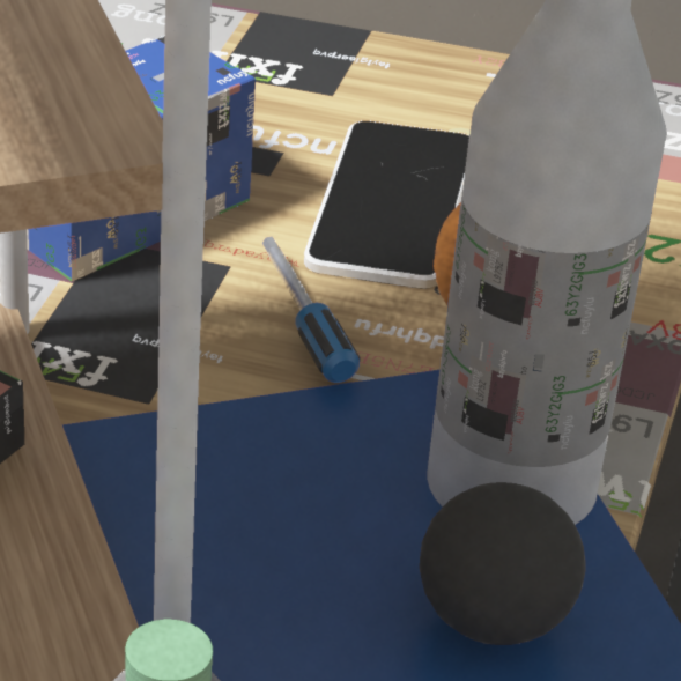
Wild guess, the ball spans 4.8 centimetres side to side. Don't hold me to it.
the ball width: 6.5 centimetres
